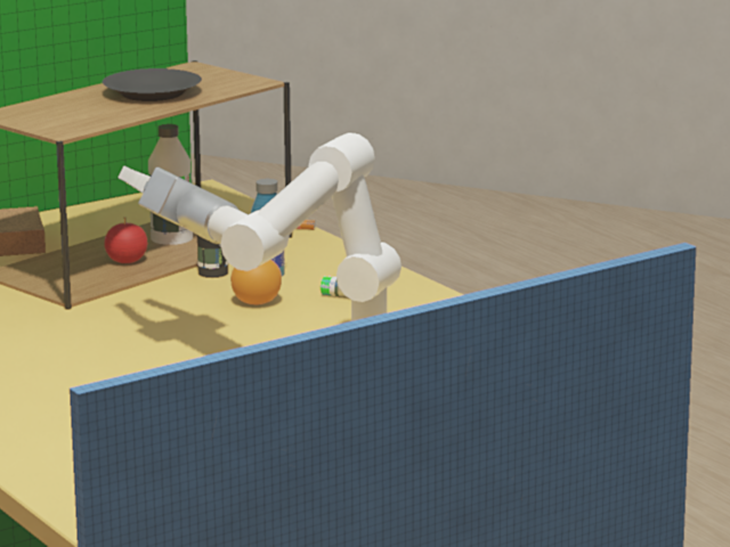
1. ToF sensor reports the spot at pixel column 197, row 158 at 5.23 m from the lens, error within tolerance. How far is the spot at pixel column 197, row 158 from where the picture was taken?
5.23 m
